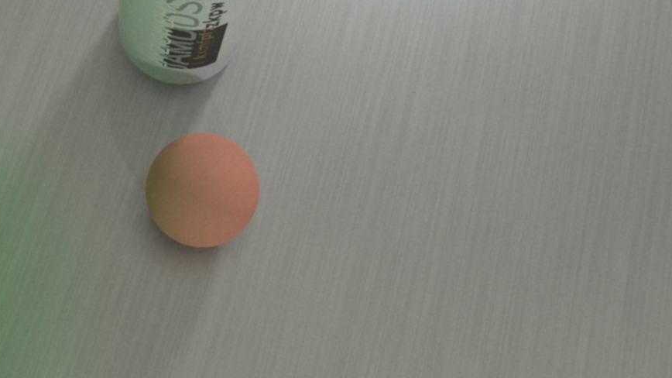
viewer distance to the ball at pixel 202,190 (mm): 281
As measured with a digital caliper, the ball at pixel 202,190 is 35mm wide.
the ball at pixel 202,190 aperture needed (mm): 35
